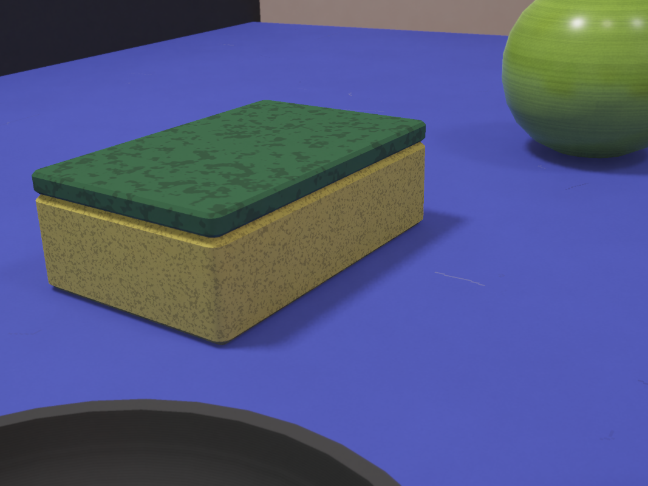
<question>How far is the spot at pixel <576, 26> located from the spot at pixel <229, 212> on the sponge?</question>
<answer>17.3 centimetres.</answer>
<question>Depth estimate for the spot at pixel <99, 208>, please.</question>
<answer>20.7 centimetres.</answer>
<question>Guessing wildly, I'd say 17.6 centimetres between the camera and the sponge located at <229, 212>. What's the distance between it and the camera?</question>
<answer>18.9 centimetres.</answer>
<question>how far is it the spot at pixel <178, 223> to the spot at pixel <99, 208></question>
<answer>2.7 centimetres.</answer>
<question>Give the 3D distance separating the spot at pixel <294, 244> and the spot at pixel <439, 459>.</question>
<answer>7.4 centimetres.</answer>
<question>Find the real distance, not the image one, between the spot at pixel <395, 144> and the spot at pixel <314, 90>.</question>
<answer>23.5 centimetres.</answer>
